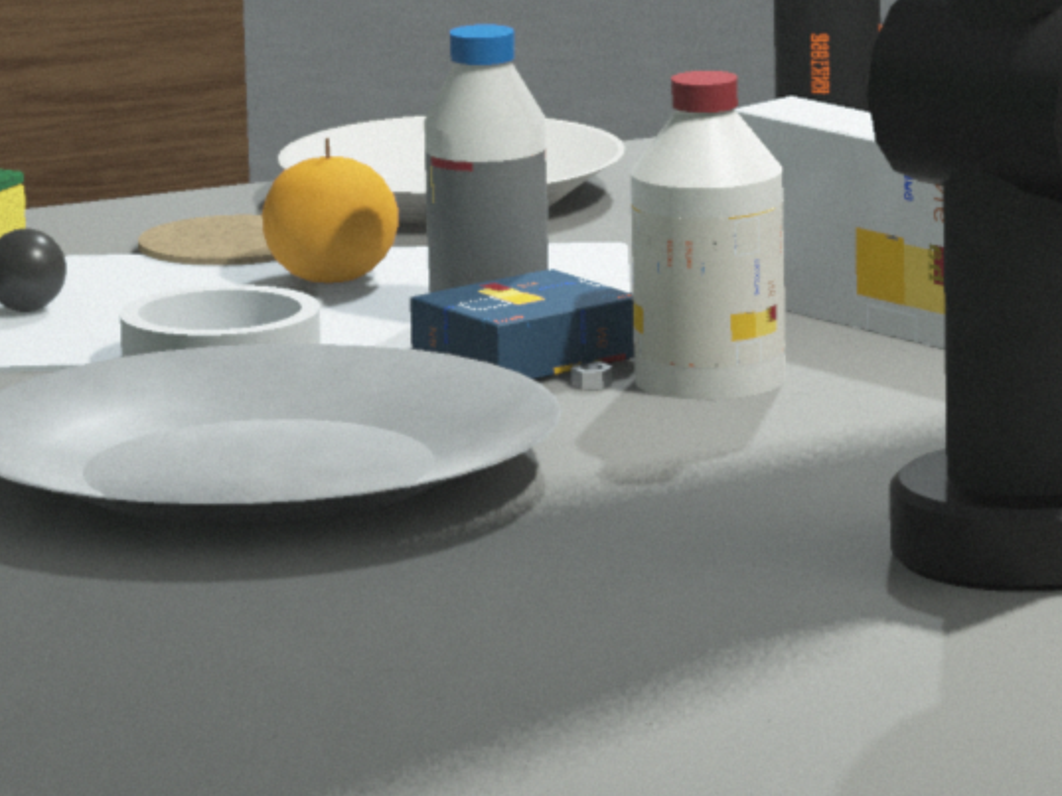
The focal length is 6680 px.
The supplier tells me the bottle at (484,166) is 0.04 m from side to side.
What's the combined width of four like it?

0.16 m

